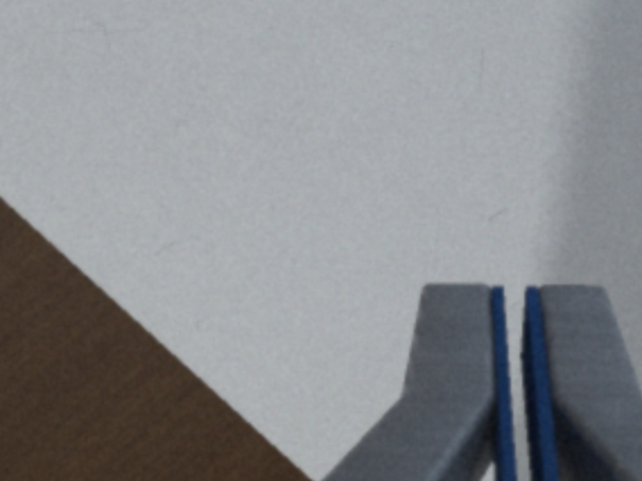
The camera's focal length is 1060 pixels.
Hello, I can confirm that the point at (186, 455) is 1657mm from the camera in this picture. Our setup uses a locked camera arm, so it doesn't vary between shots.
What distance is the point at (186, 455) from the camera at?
1657mm
